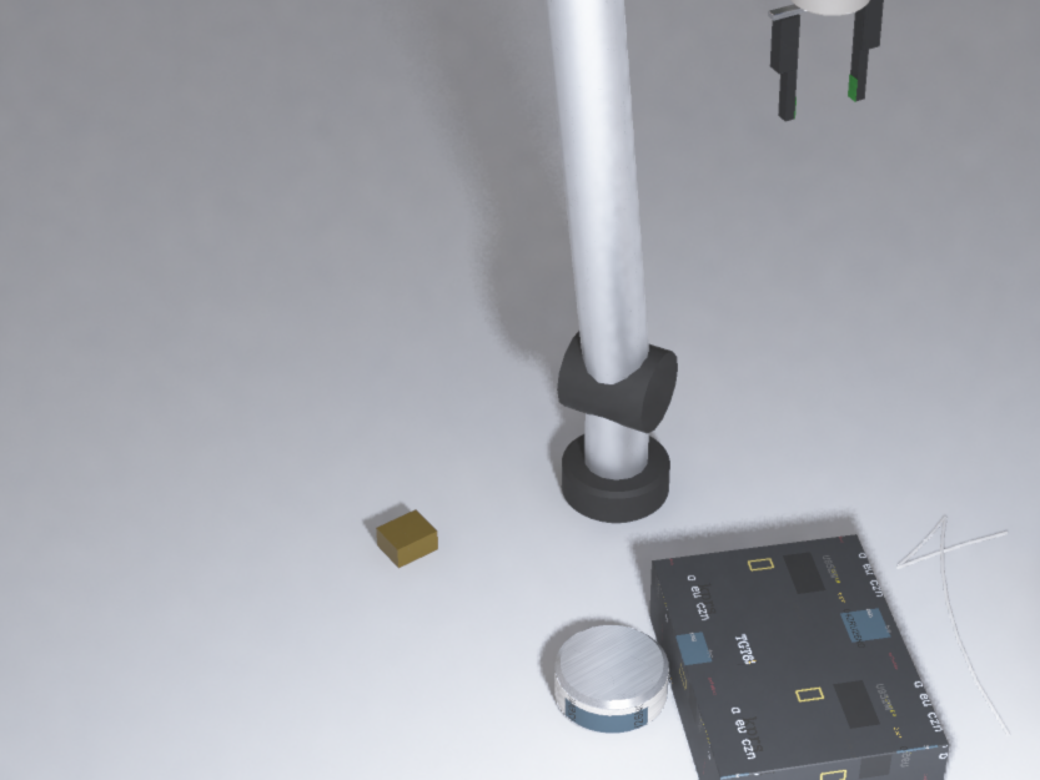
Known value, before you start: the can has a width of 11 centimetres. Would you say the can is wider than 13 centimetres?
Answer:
no
